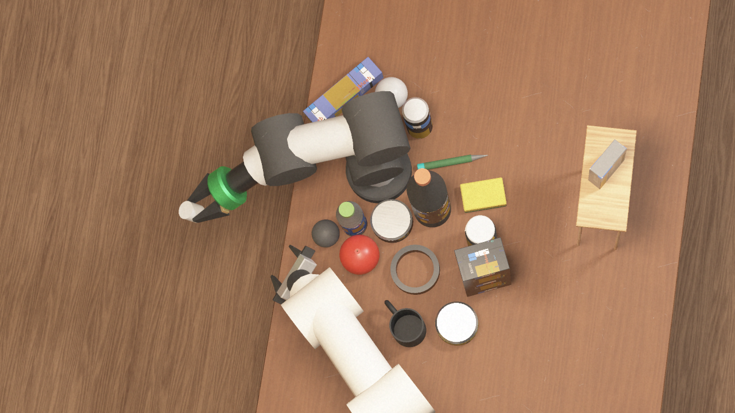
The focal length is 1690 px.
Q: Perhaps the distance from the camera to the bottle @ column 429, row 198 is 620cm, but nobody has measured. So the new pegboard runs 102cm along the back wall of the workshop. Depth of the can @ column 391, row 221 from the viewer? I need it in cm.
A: 338cm
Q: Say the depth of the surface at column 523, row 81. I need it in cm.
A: 345cm
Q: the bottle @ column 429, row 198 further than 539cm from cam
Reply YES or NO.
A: NO
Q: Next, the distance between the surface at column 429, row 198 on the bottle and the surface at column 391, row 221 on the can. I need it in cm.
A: 20cm
